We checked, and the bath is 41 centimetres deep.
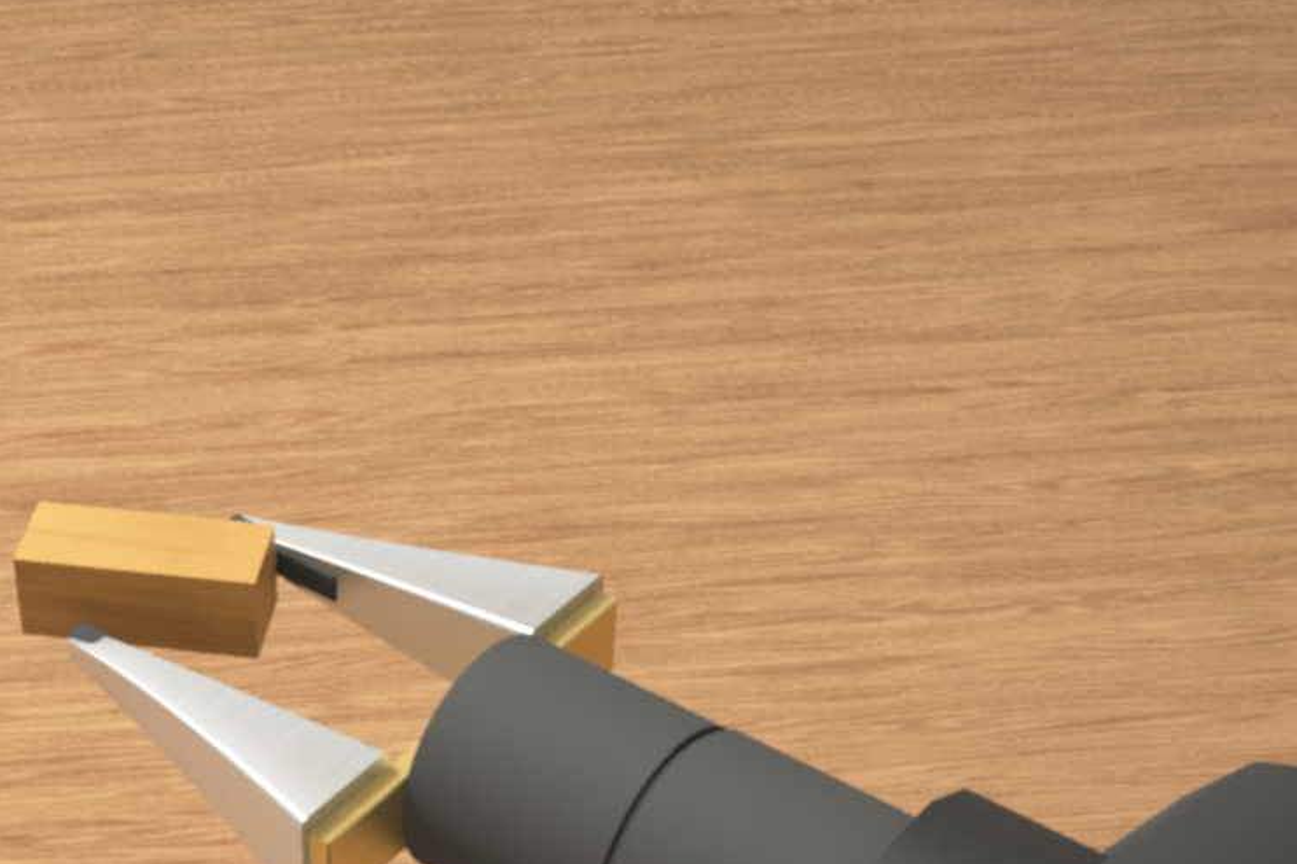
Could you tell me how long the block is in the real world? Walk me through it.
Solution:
Distance ≈ 66.7 cm
Edge pixels: (14, 566), (276, 592)
Size in the image = √((276 − 14)² + (592 − 566)²) = 263 px
Focal length ≈ 2680 px
True size = distance × size in the image / focal length = 66.7 × 263 / 2680 = 6.5 cm
